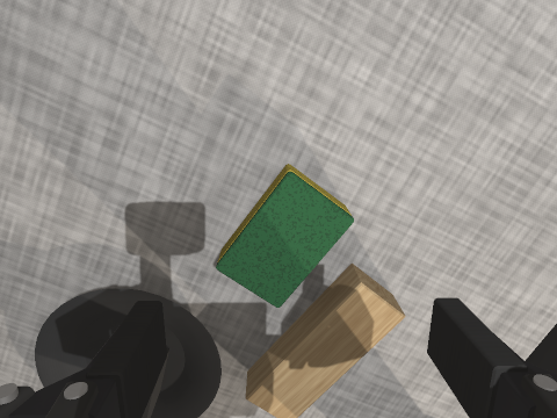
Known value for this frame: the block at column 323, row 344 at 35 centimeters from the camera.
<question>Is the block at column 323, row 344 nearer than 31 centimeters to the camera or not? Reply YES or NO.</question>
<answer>NO.</answer>
